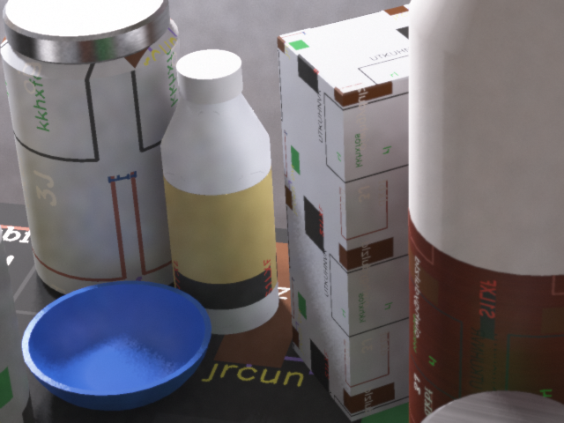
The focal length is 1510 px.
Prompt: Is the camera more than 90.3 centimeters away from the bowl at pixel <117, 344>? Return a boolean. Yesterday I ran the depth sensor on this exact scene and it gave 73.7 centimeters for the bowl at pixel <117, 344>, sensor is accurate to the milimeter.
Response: false

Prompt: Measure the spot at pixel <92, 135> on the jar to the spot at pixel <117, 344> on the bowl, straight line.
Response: 10.4 centimeters

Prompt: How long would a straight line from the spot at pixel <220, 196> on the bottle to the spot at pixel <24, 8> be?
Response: 13.2 centimeters

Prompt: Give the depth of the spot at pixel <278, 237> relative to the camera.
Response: 81.8 centimeters

